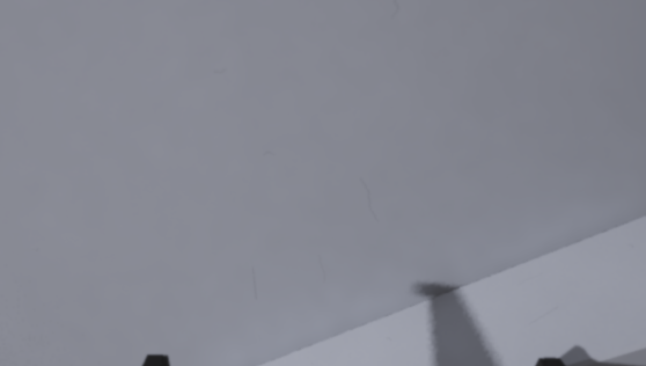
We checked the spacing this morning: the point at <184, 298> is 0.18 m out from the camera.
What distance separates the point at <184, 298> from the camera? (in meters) 0.18 m.
